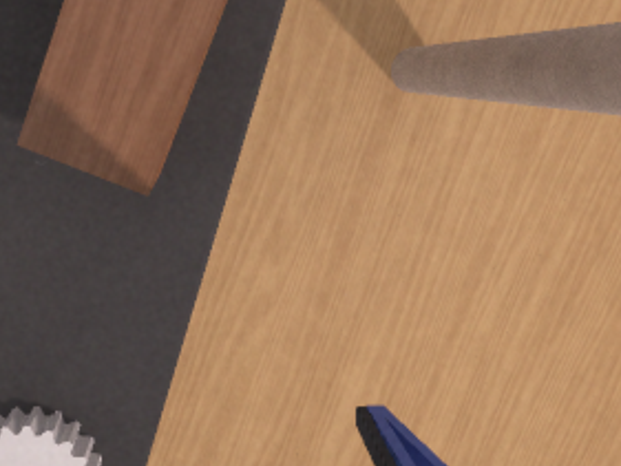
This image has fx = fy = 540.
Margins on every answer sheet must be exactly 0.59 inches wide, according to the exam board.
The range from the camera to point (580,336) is 54 inches.
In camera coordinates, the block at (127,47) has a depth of 6 inches.
